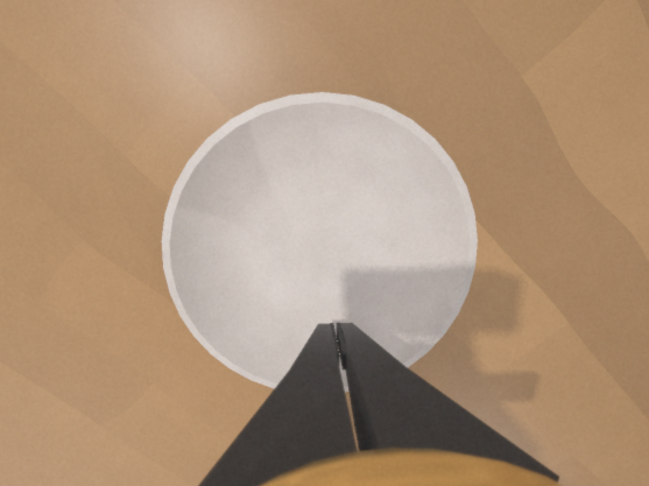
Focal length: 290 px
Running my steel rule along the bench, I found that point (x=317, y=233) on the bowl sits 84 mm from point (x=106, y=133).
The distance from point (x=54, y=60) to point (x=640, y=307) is 249 mm.
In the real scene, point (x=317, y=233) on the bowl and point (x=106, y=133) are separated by 84 mm, point to point.
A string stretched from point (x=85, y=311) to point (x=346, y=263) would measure 113 mm.
